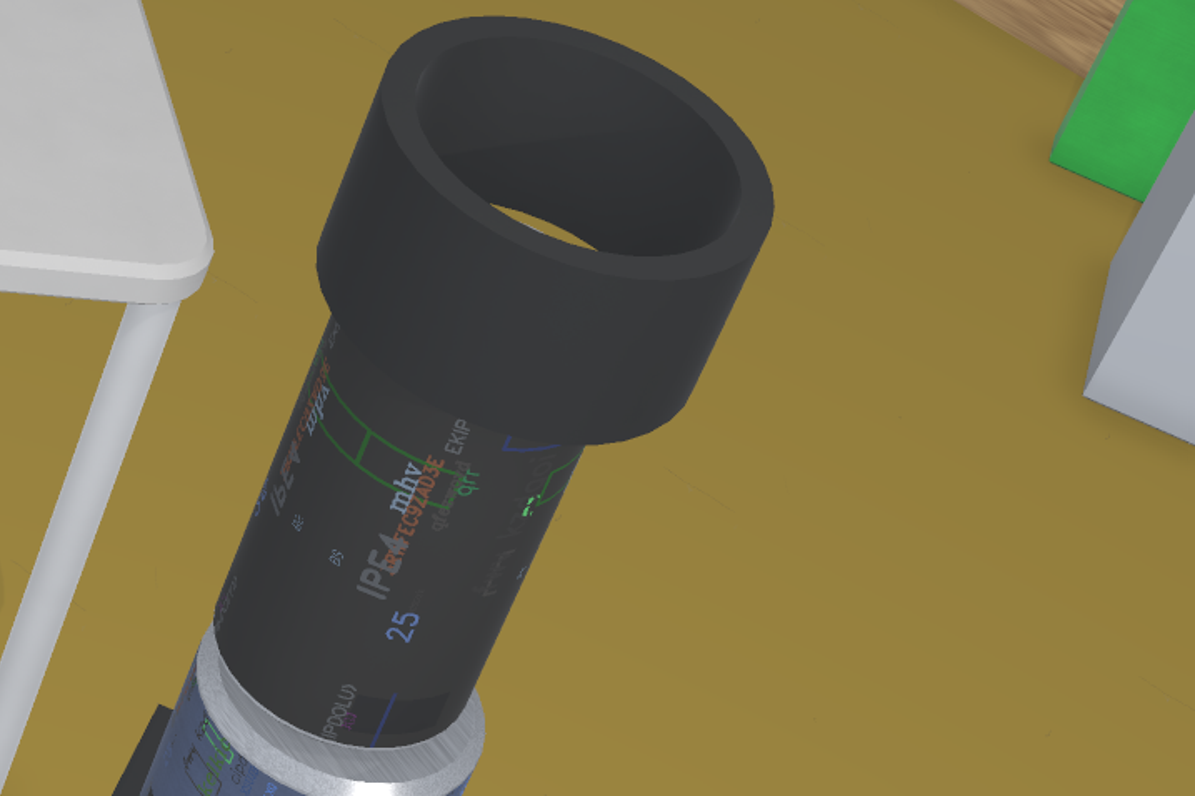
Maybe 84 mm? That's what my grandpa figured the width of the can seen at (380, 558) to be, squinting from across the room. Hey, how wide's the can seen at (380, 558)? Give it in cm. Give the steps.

Depth: about 90.1 cm
Edges: (259, 498), (507, 612)
Size in pixels = sqrt((507 - 259)^2 + (612 - 498)^2) = 273 px
Focal length: about 3830 px
Physical size = depth * size in pixels / focal length = 90.1 * 273 / 3830 = 6.4 cm
